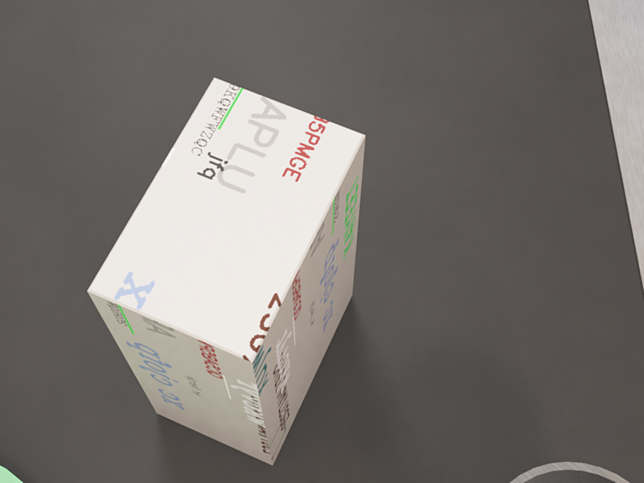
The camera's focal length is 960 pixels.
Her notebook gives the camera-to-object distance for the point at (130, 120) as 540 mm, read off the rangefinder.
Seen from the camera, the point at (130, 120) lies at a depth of 540 mm.
